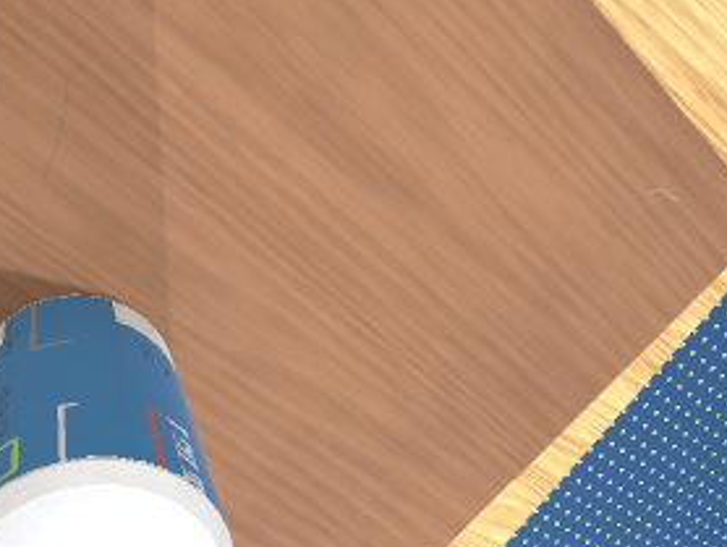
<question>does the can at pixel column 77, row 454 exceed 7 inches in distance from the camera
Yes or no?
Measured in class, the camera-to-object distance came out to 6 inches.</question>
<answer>No</answer>
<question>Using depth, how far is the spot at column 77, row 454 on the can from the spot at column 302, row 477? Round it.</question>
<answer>6 inches</answer>
